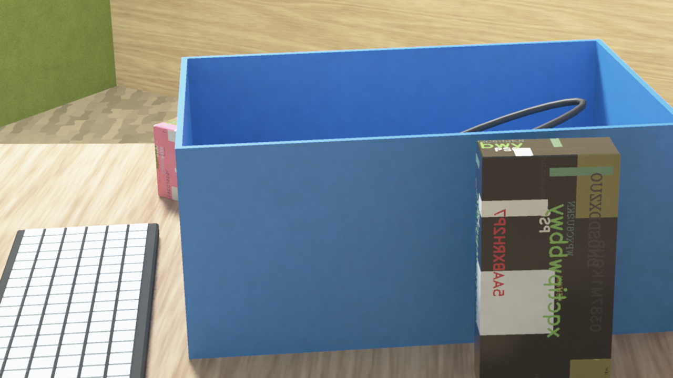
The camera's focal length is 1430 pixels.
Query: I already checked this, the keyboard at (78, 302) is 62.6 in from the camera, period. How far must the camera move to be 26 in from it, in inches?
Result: Going by the figure you gave, it's 36.6 in.
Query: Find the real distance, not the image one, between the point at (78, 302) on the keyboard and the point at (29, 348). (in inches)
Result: 4.6 in
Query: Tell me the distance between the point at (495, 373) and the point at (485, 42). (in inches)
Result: I get 172.4 in.
